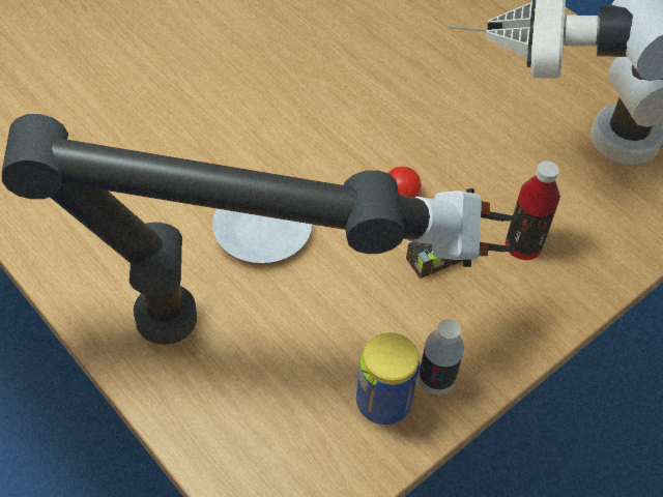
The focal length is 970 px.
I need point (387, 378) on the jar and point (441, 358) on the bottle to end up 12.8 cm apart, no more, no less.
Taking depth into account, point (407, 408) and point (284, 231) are 36.3 cm apart.
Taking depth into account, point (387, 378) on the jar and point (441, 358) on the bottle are 9.4 cm apart.
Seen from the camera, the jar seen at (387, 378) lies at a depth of 121.4 cm.
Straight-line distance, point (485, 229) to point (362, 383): 39.2 cm.
